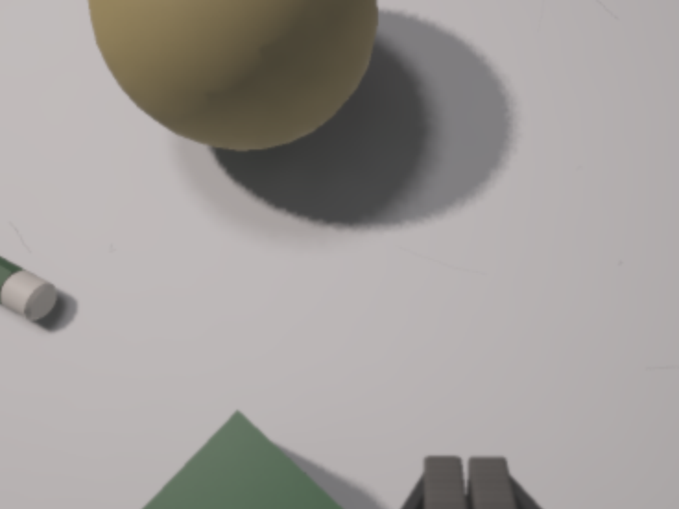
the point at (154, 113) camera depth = 0.188 m
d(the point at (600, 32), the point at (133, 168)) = 0.134 m
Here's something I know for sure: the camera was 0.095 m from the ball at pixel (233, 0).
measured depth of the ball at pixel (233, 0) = 0.095 m
